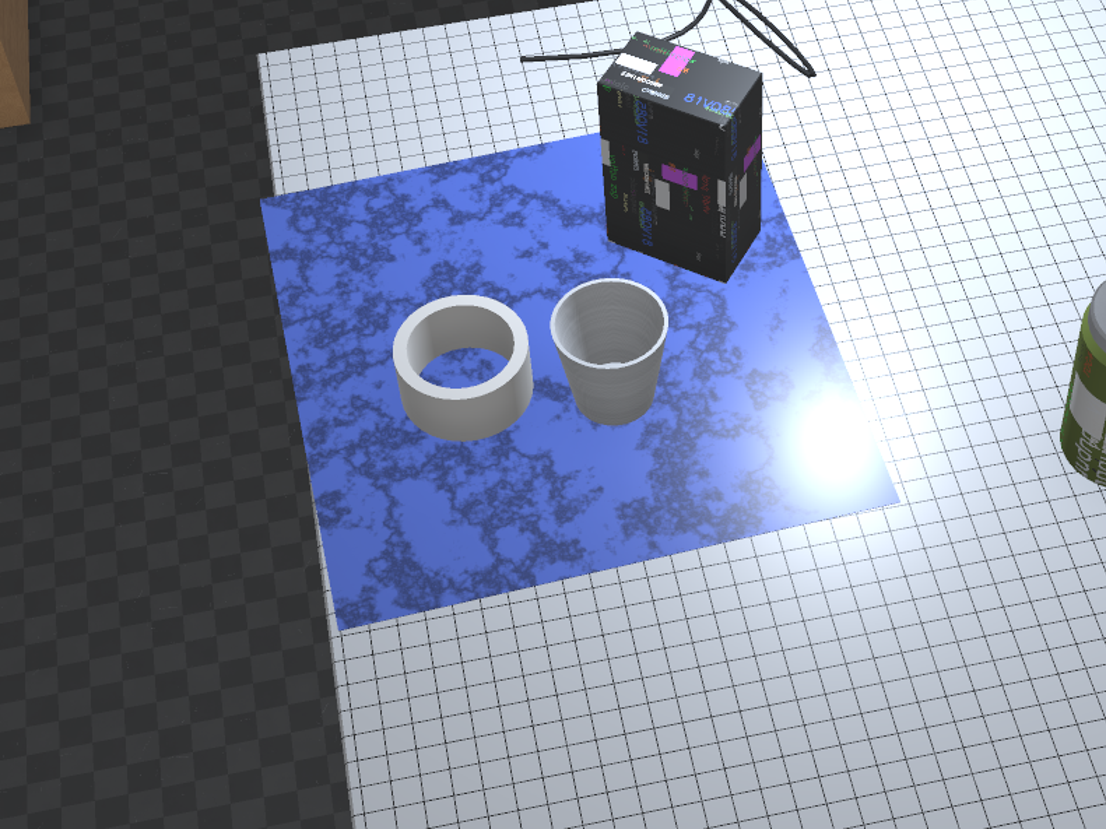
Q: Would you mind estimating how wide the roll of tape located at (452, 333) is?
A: About 0.09 m.
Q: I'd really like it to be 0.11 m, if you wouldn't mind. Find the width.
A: About 0.09 m.
